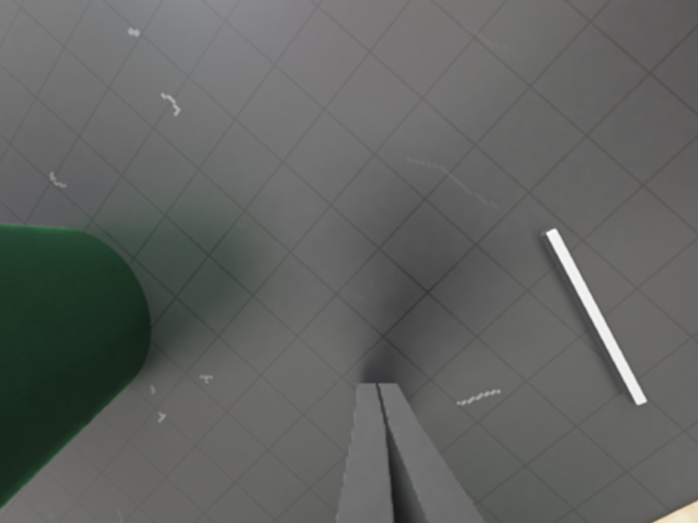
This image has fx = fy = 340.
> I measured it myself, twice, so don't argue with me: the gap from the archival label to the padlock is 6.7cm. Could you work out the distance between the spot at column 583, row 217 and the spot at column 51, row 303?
12.1cm.
